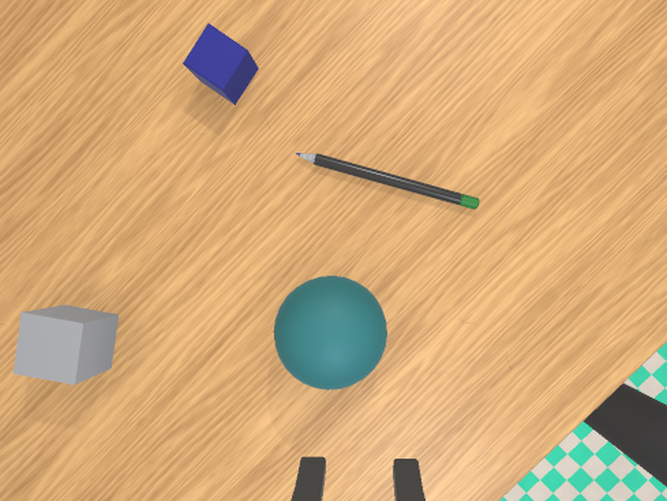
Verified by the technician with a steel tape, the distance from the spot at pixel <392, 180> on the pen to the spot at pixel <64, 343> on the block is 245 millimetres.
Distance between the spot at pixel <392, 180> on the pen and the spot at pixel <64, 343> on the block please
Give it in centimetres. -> 24.5 centimeters.
